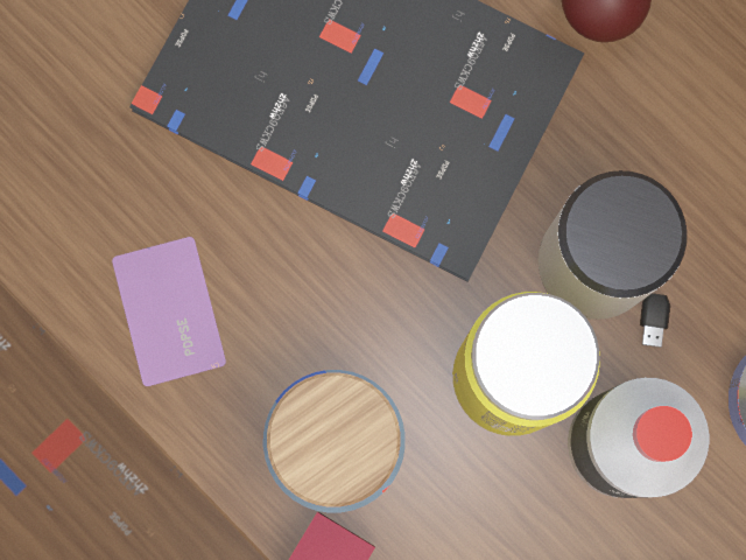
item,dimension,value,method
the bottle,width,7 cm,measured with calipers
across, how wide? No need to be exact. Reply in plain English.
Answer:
The answer is 7 cm.
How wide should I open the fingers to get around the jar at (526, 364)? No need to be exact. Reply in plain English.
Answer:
8 cm wide.
